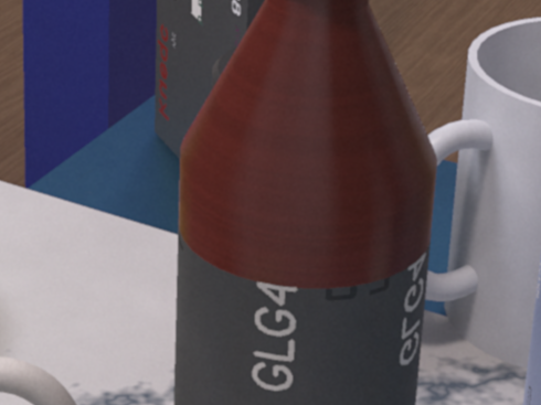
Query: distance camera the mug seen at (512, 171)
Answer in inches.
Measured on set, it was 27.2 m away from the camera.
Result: Roughly 27.2 inches. The 27.2 m figure must have the wrong number or unit.
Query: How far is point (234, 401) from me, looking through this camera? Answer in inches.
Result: Maybe 20.7 inches.
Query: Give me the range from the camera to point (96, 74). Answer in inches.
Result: 70.4 inches or so.
